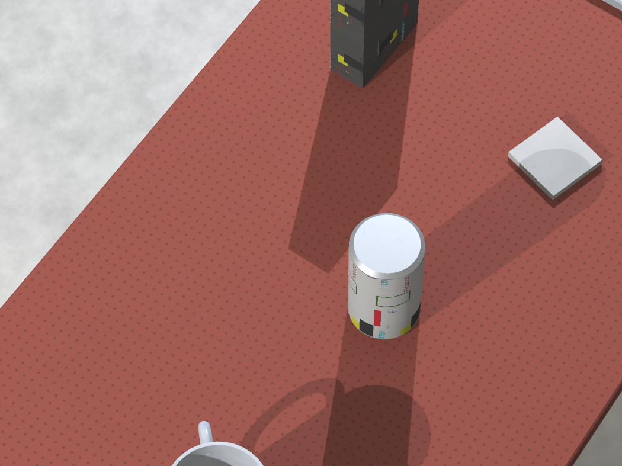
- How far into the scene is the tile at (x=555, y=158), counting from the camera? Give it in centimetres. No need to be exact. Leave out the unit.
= 191
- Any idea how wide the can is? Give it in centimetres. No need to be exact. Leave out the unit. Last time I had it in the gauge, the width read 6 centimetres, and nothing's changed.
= 6
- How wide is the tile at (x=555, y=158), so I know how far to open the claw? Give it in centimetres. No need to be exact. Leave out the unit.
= 6
